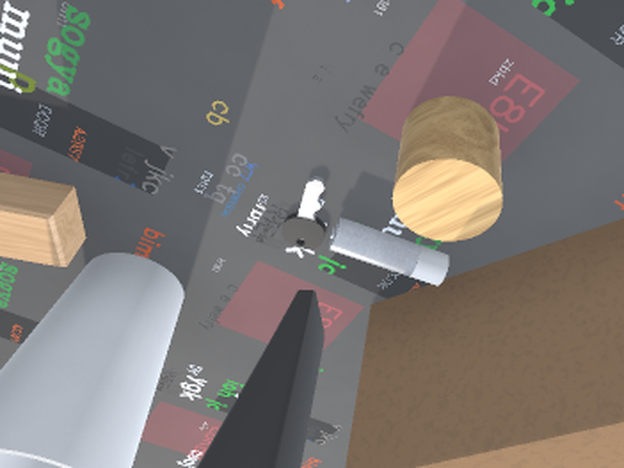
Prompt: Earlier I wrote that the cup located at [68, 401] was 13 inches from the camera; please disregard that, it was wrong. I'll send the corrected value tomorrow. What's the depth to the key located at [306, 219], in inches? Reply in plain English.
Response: Roughly 10.3 inches from the viewpoint.

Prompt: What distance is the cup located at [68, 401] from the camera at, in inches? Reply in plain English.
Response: It's roughly 9.7 inches from the lens.

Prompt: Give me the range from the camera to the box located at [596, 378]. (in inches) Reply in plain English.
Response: Close to 7.7 inches.

